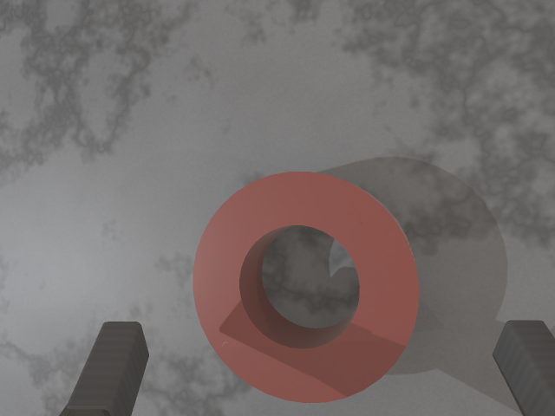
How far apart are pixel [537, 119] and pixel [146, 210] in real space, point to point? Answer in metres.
approximately 0.119 m

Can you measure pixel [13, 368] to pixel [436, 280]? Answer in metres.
approximately 0.156 m

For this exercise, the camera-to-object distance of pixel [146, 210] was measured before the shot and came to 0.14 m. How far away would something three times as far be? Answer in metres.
0.42 m

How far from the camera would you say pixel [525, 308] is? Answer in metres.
approximately 0.109 m

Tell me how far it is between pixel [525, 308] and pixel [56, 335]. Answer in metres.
approximately 0.15 m

